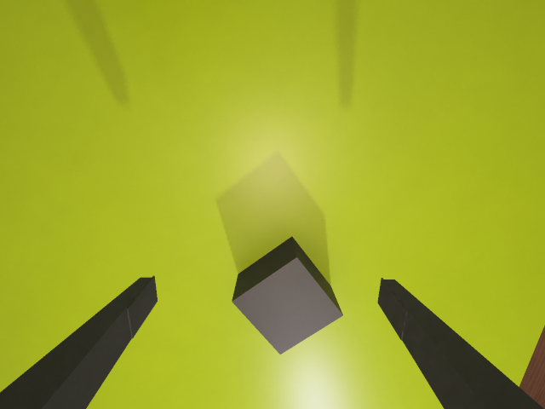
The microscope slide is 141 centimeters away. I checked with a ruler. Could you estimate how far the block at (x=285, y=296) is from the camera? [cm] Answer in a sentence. The block at (x=285, y=296) has a depth from the camera of 15 cm.
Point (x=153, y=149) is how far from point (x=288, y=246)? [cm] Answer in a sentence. The 3D distance between point (x=288, y=246) and point (x=153, y=149) comes to 10.3 cm.
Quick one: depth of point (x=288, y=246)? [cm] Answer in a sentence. The depth of point (x=288, y=246) is 16.4 cm.
